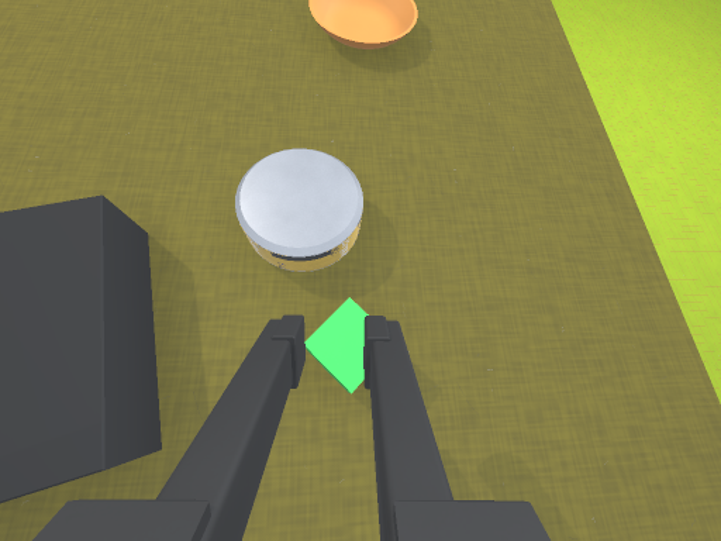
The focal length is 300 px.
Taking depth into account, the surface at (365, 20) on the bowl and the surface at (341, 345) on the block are 13.5 in apart.
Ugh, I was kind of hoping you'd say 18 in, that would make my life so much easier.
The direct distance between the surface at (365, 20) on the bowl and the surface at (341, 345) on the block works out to 13.5 in.
